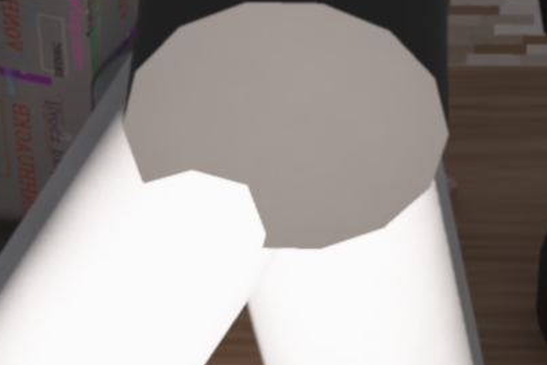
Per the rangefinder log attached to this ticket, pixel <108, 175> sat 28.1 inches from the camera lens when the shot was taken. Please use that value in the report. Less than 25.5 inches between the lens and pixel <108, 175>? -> No.
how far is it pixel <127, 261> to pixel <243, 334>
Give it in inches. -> 30
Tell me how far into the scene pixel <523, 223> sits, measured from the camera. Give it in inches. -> 60.4
